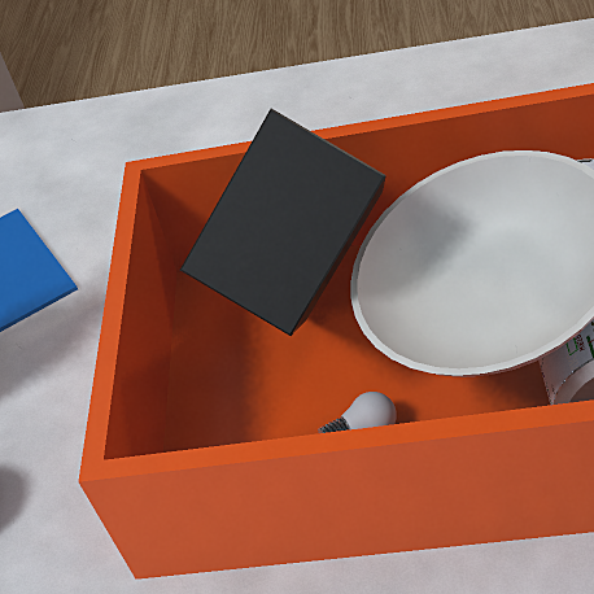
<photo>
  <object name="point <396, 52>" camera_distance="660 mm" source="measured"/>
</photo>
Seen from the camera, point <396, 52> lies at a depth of 660 mm.
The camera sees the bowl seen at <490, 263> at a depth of 414 mm.
